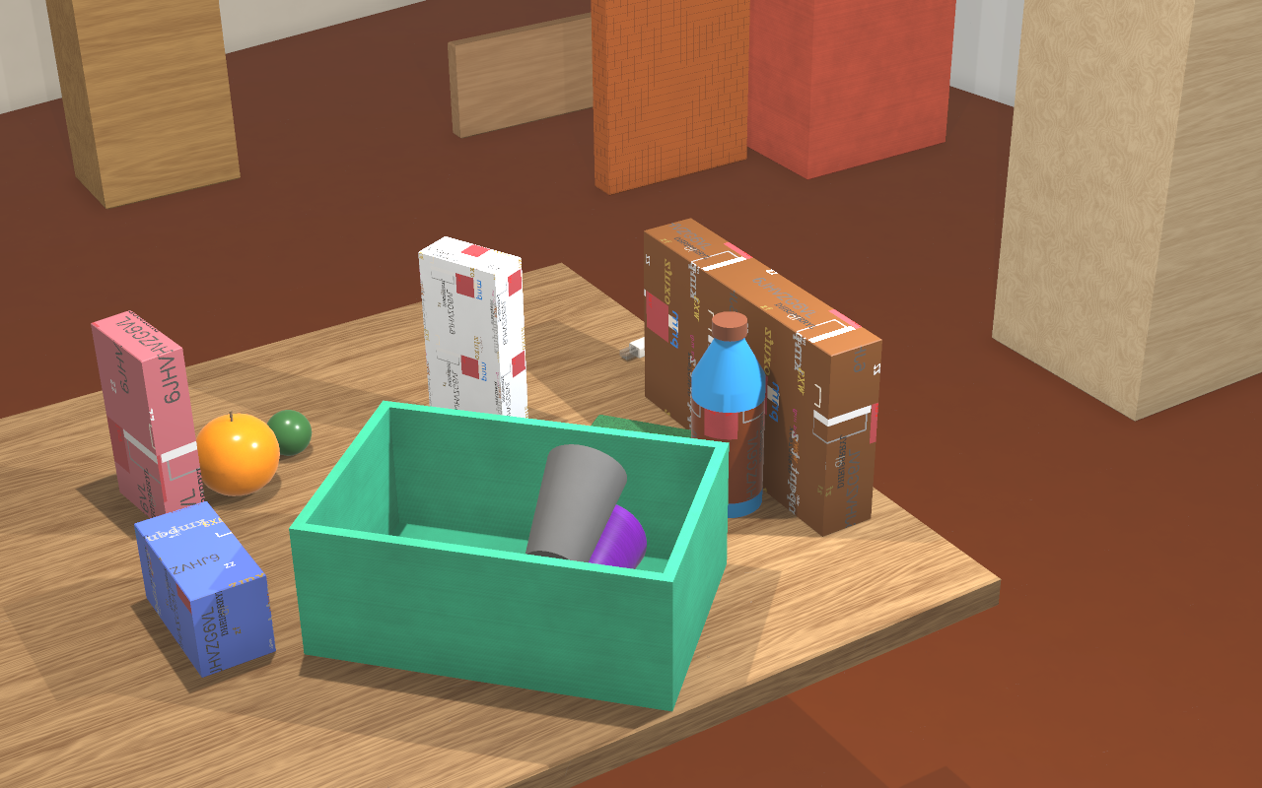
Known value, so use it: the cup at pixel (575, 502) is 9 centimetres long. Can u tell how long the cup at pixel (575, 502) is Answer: 9 centimetres
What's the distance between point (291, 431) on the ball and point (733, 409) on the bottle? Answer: 41 centimetres
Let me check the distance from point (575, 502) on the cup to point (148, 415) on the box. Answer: 38 centimetres
